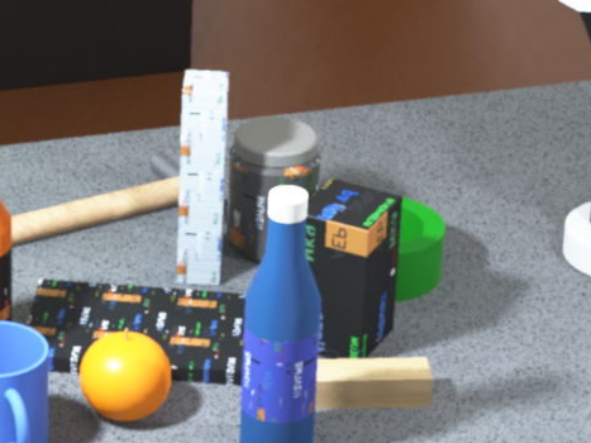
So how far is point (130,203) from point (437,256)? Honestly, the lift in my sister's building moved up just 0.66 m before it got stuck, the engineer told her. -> 0.3 m
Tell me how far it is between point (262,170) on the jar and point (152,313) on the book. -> 0.17 m
